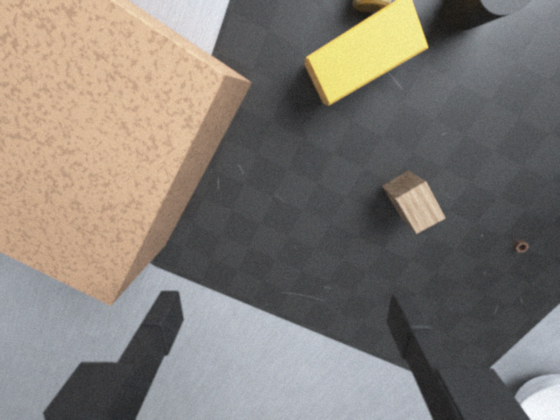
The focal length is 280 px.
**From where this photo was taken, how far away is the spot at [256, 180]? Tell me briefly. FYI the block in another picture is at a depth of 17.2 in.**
Roughly 10.1 in from the viewpoint.

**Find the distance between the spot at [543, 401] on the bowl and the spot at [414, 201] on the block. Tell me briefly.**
About 13.1 in, straight-line.

